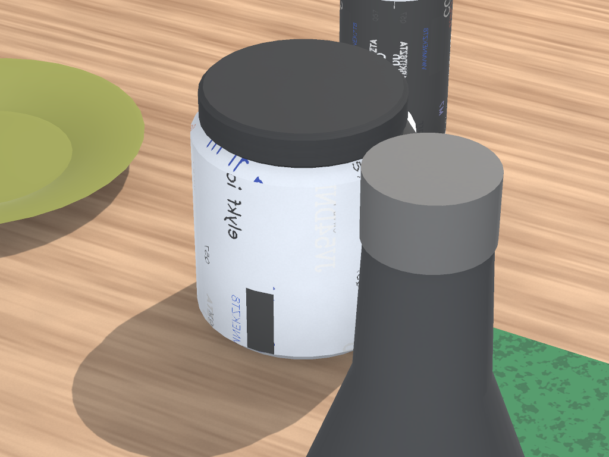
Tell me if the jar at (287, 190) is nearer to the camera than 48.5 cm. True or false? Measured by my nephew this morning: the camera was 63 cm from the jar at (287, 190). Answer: false
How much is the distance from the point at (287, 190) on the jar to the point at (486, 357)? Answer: 26.7 cm
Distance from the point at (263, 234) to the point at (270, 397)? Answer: 6.7 cm
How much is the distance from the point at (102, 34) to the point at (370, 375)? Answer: 59.5 cm
